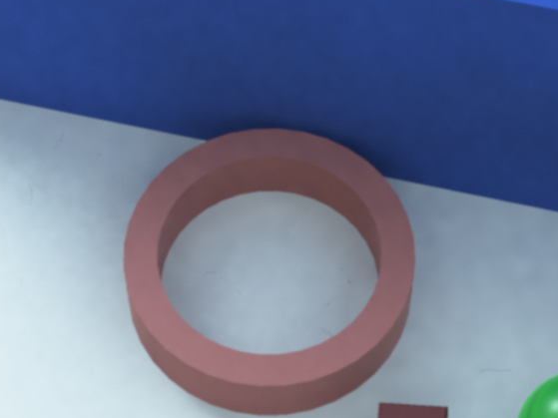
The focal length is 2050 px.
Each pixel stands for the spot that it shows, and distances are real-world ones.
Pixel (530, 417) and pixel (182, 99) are 17 cm apart.
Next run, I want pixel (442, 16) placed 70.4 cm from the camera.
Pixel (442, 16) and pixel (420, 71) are 3.3 cm apart.
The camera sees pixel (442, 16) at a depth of 64.1 cm.
